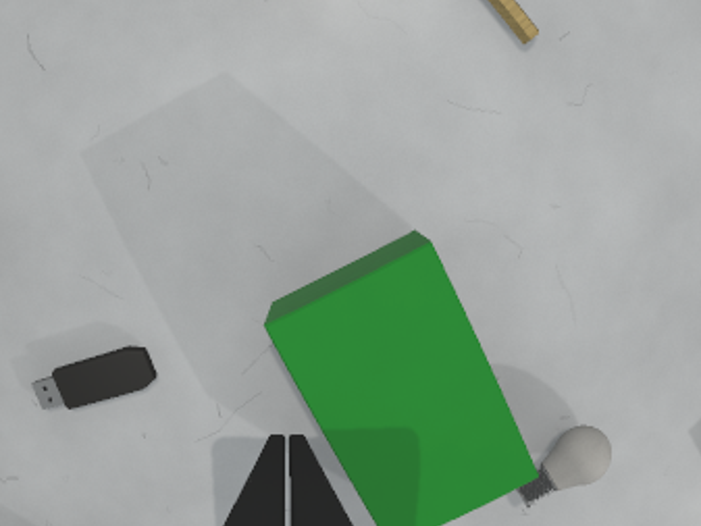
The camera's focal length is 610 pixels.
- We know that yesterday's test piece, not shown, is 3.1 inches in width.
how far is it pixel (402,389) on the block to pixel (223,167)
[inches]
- 4 inches.
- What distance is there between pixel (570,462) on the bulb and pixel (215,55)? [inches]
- 8.1 inches.
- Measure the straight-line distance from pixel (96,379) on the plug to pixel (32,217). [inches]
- 2.7 inches.
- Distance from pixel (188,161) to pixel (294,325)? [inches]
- 3 inches.
